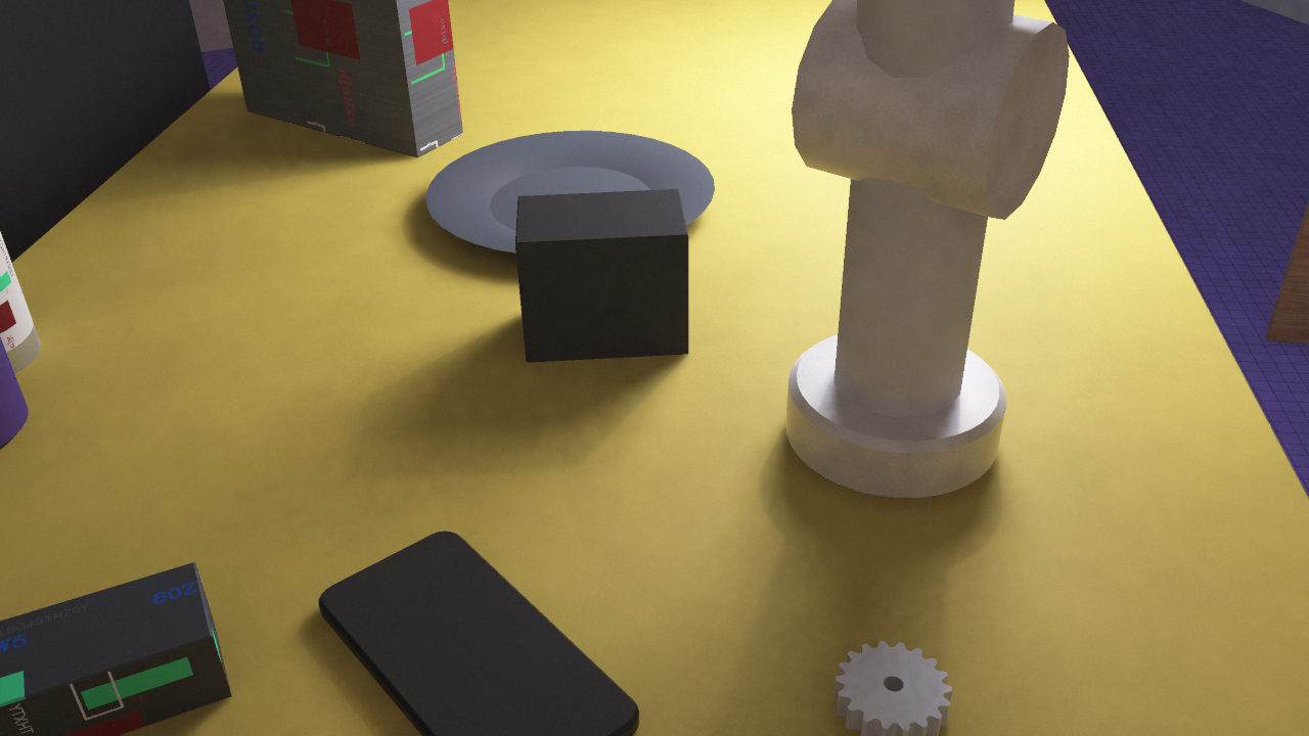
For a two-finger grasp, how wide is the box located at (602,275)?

Close to 0.092 metres.

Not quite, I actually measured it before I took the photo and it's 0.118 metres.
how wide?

0.118 metres wide.

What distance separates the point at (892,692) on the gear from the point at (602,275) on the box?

I get 0.364 metres.

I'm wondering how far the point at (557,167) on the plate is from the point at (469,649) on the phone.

0.617 metres

